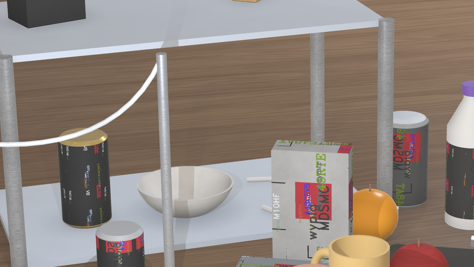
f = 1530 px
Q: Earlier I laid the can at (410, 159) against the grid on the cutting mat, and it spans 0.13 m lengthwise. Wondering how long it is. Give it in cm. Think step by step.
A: Physical size ≈ 13.0 cm (as stated)
Answer: 13.0 cm
